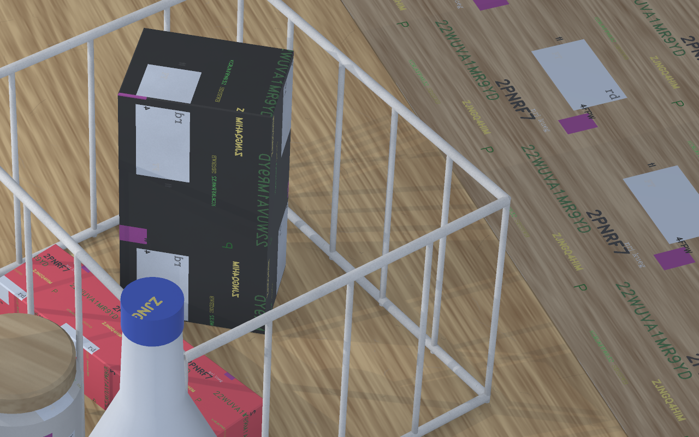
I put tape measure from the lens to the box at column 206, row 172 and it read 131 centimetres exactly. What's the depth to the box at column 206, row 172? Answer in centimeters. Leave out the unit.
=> 131
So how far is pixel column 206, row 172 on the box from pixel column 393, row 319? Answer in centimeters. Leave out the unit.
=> 13
